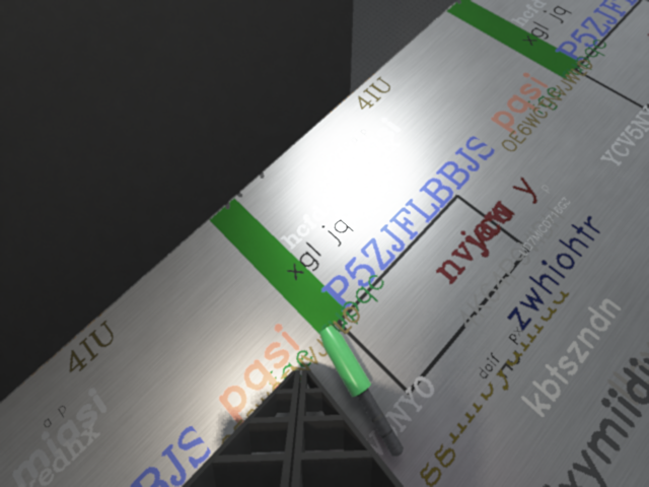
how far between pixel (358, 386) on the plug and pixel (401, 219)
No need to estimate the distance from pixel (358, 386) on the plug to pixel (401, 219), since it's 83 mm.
You said it's 83 mm.

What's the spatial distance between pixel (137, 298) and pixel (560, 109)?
254 mm

